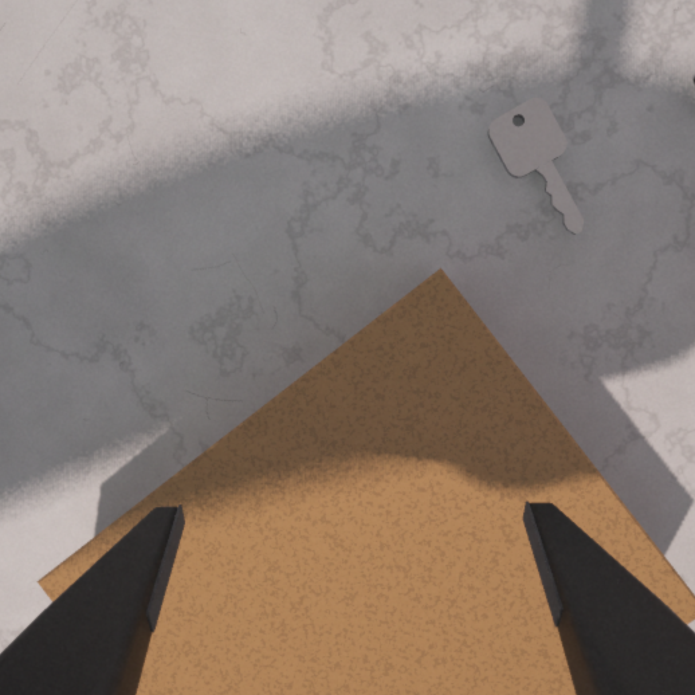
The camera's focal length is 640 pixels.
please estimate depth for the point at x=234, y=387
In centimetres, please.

23 cm

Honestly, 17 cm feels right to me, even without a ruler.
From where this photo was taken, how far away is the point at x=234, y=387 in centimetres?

23 cm

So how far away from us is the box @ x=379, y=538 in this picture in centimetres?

19 cm

